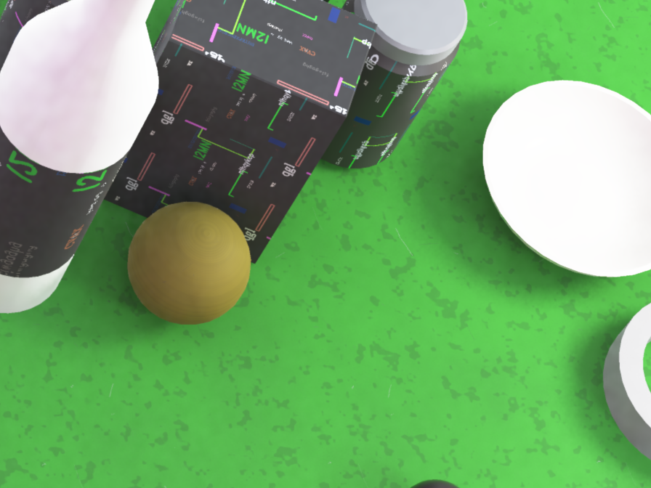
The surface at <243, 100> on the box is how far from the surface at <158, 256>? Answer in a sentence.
I get 10 centimetres.
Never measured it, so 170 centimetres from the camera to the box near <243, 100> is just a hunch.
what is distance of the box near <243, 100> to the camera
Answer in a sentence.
The box near <243, 100> sits about 179 centimetres away.
